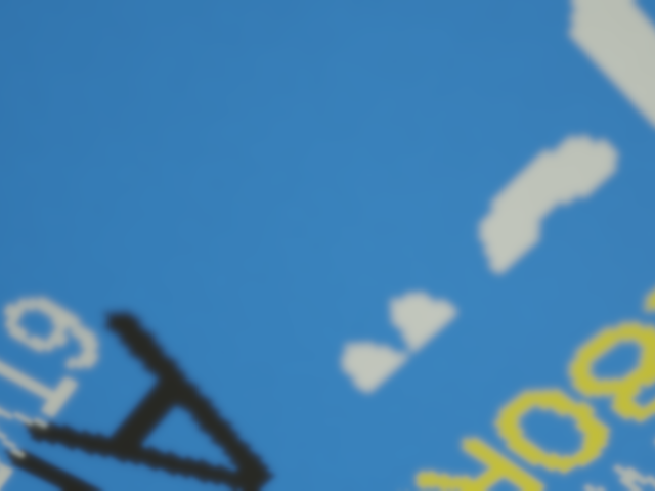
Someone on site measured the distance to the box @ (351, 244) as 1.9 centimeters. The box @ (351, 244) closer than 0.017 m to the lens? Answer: No.
